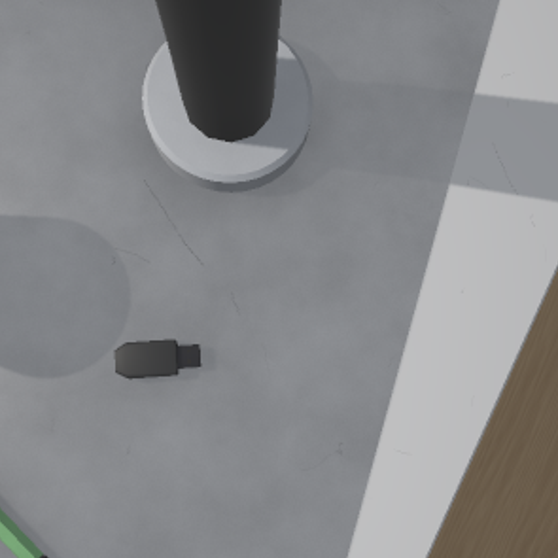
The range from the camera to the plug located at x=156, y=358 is 338 mm.
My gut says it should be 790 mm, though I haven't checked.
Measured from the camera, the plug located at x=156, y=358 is 338 mm away.
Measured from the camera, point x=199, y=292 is 355 mm away.
